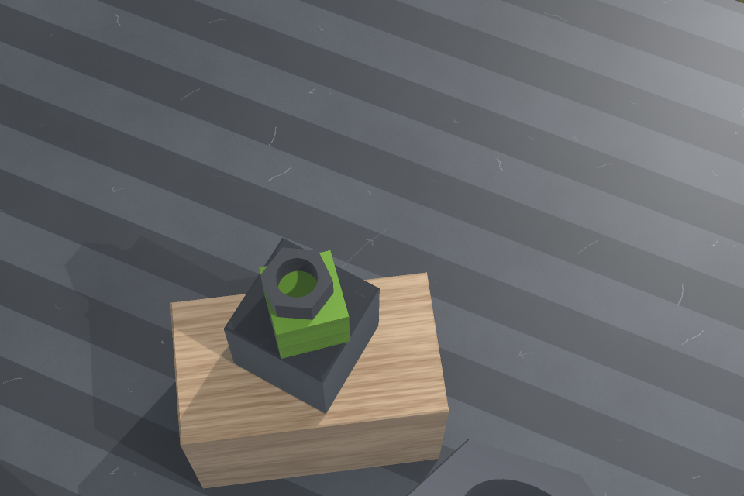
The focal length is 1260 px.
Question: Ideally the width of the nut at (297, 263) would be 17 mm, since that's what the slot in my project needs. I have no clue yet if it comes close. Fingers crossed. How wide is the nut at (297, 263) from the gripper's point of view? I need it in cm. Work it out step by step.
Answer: Depth ≈ 38.4 cm
Opposite edges: (268, 296), (327, 269)
Apparent size = √((327 − 268)² + (296 − 269)²) = 65 px
True size = depth × apparent size / focal length = 38.4 × 65 / 1260 = 2.0 cm
